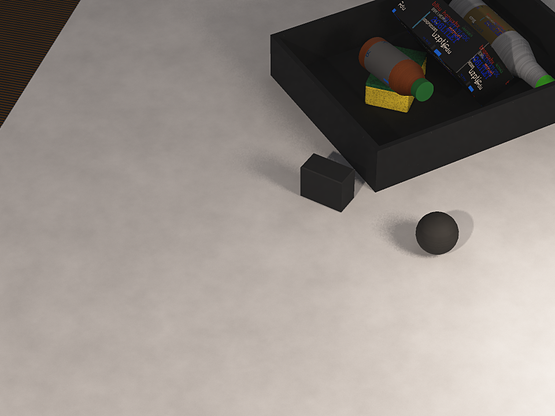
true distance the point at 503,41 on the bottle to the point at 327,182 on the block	1.3 ft
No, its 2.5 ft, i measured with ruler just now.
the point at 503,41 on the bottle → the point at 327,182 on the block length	2.5 ft
